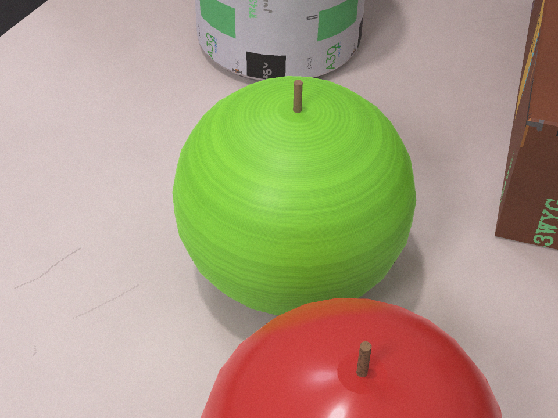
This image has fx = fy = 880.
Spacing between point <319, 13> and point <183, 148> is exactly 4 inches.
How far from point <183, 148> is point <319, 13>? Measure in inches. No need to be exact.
4 inches
